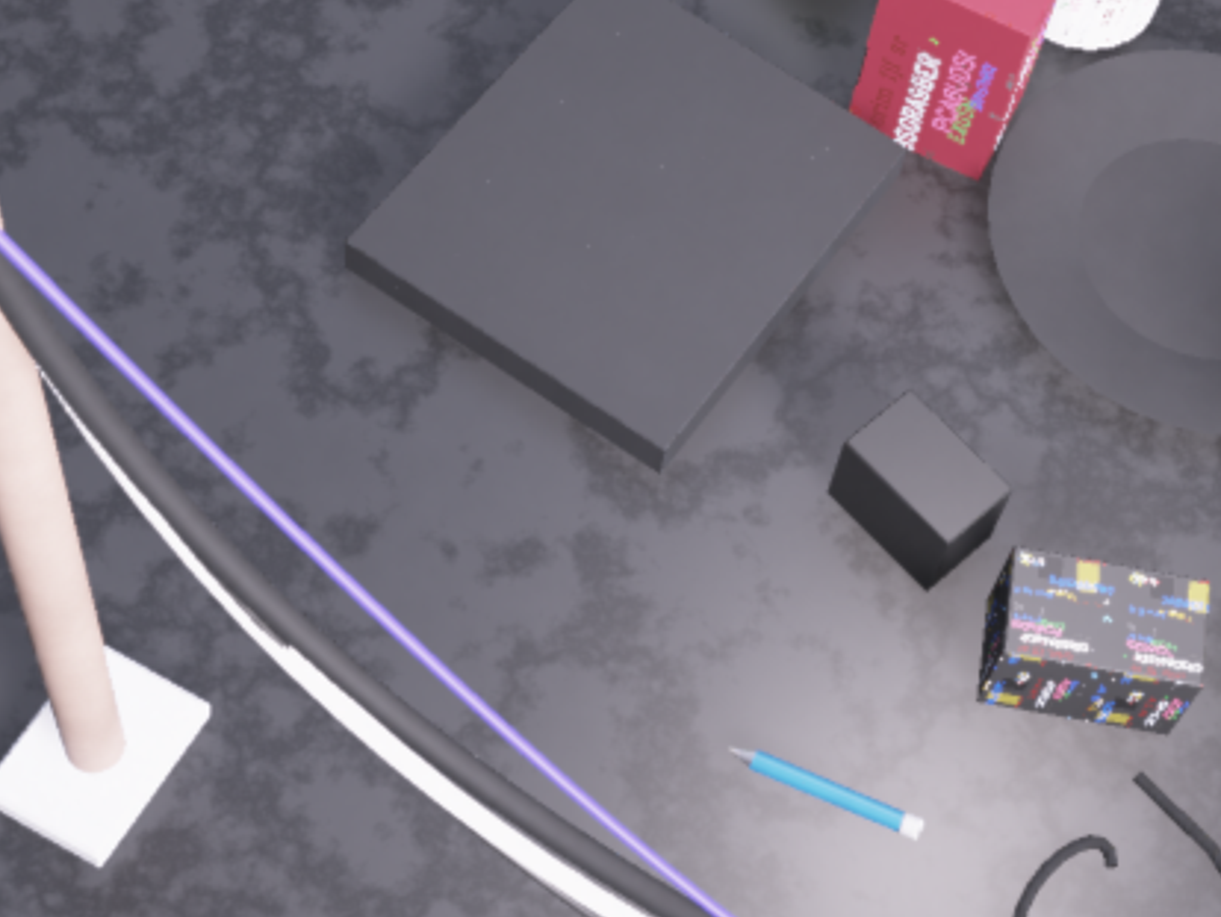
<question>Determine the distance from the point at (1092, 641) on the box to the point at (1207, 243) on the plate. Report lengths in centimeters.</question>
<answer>26.5 centimetres</answer>
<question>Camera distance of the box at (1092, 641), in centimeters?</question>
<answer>111.3 centimetres</answer>
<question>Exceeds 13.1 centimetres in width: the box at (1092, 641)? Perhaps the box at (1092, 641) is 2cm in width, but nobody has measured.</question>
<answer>No</answer>
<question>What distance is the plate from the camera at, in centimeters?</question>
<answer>129.3 centimetres</answer>
